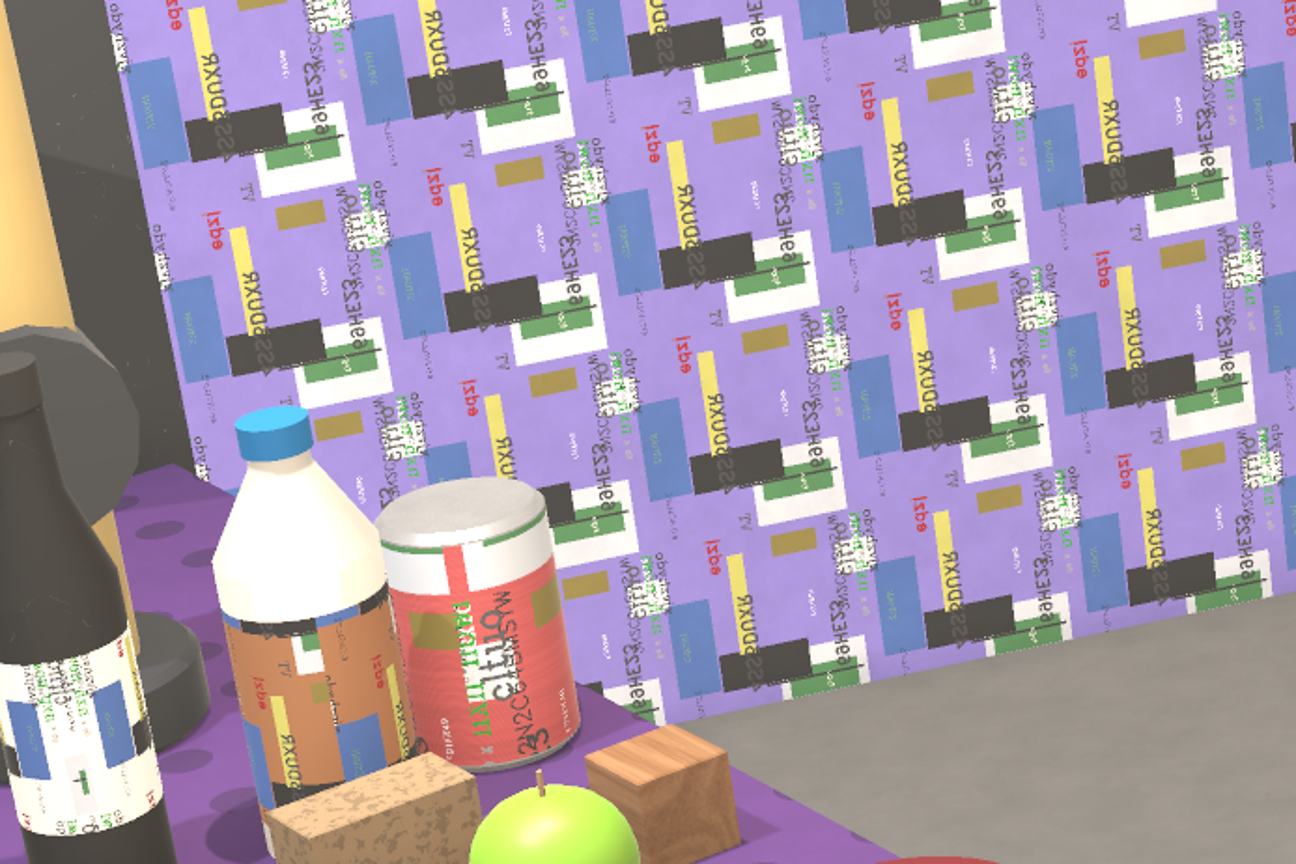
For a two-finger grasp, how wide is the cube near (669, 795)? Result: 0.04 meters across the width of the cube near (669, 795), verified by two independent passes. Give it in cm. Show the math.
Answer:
True span = 4.0 cm (as stated)
So the width is 4.0 cm.
